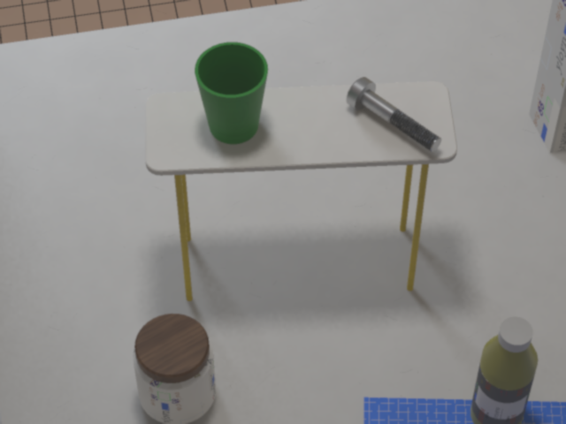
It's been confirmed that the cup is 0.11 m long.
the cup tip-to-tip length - 0.11 m
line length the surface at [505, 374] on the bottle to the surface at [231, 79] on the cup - 0.44 m
